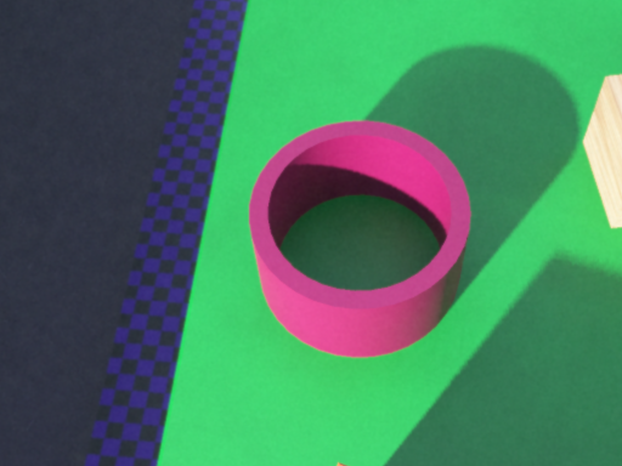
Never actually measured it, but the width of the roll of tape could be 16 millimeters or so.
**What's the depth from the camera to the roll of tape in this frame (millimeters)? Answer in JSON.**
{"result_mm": 429}

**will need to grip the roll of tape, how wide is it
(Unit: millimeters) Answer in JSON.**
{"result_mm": 87}

